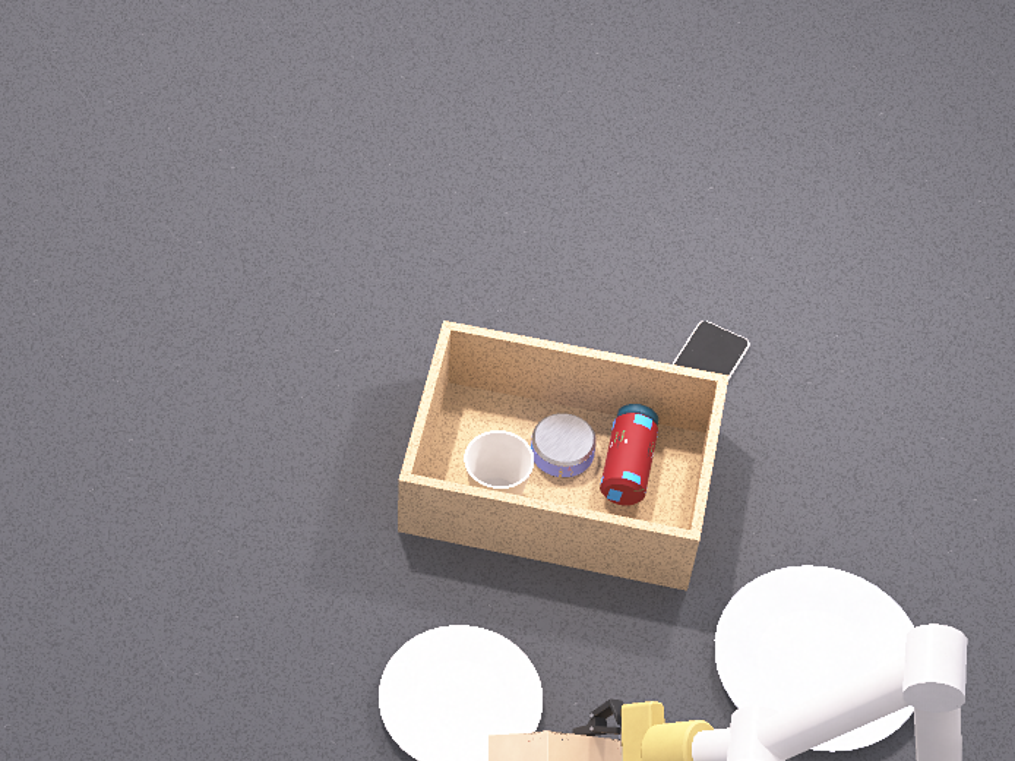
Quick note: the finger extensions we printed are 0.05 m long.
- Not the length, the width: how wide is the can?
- about 0.08 m
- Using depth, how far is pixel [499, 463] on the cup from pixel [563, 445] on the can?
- about 0.09 m
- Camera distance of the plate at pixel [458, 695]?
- about 2.59 m
